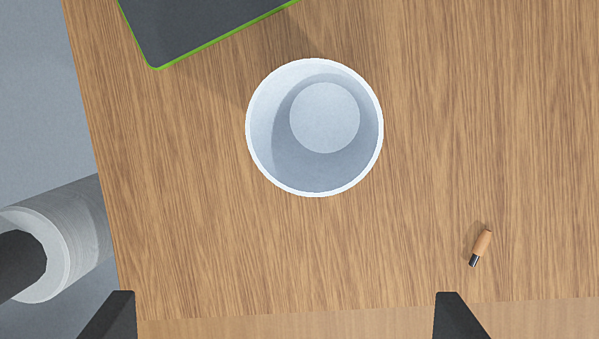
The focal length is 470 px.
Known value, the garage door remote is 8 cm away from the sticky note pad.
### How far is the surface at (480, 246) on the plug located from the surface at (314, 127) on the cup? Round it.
16 cm

